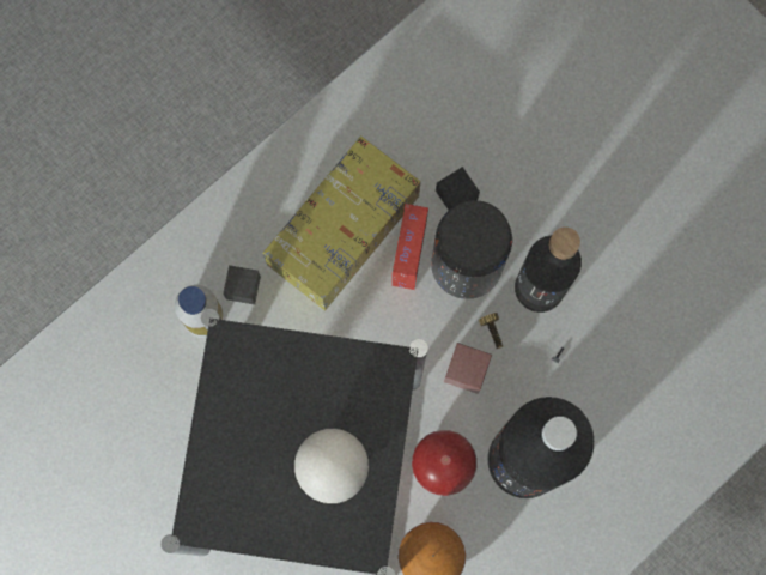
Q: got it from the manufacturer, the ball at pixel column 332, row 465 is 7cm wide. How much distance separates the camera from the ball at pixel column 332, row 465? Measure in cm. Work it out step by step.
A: Physical span = 7.0 cm (as stated)
Endpoints: (295, 465), (368, 465)
Span in pixels = 368 - 295 = 73 px
Focal length ~ 1350 px
Distance from the camera = focal length * physical span / span in pixels = 1350 * 7.0 / 73 = 129.5 cm
